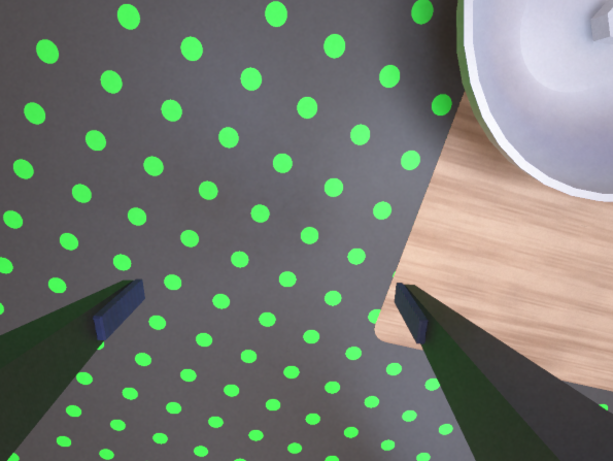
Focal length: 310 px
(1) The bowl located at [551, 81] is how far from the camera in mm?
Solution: Approximately 148 mm
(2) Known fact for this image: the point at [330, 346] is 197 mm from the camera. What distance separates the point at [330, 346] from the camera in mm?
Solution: 197 mm
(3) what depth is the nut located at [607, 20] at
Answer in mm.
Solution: Approximately 133 mm
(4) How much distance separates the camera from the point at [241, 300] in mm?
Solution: Approximately 186 mm
